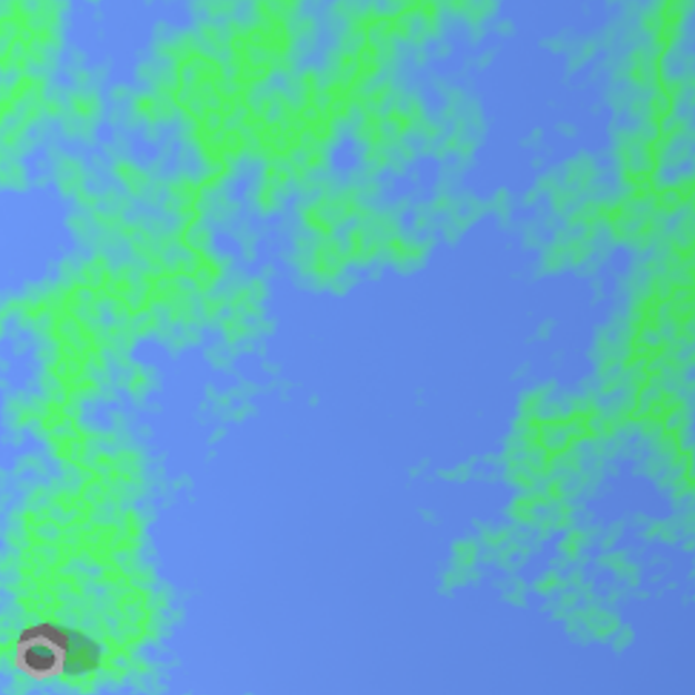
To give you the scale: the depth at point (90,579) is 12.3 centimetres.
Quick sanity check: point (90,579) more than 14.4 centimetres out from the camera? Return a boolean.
false
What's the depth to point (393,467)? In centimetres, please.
12.7 centimetres
